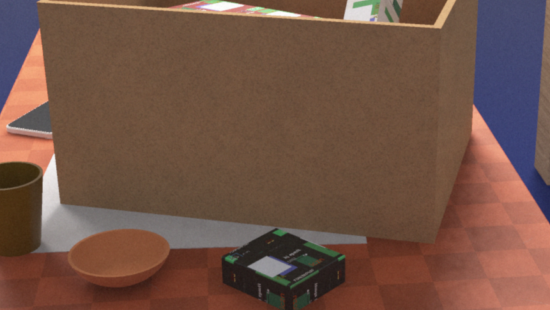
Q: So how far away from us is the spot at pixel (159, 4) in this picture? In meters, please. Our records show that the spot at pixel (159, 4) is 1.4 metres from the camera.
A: 1.4 metres
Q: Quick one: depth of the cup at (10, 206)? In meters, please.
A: approx. 1.069 metres
